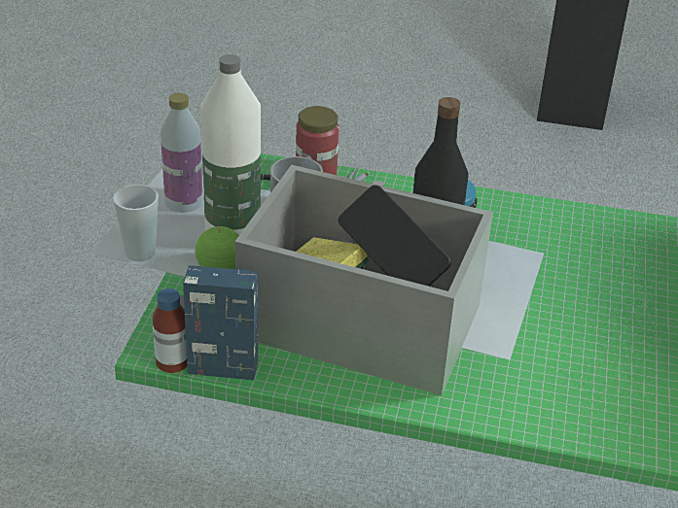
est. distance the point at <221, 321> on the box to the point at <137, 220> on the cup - 0.9 ft
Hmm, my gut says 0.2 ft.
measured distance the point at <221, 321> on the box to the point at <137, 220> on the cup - 0.9 ft
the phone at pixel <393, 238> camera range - 5.1 ft
